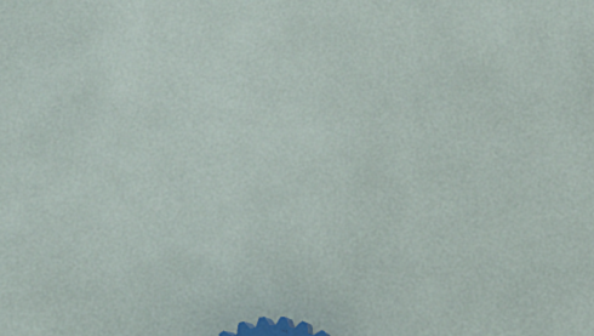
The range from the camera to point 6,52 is 21.2 centimetres.
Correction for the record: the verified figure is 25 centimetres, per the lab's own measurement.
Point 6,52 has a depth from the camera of 25 centimetres.
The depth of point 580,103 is 23 centimetres.
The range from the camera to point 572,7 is 23.5 centimetres.
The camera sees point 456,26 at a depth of 23.8 centimetres.
